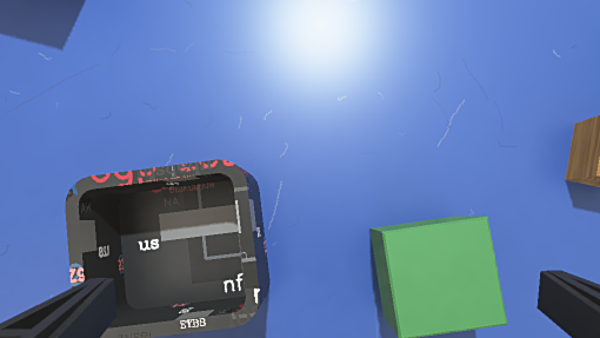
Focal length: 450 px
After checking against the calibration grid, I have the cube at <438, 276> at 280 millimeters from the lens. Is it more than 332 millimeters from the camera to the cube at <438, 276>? no
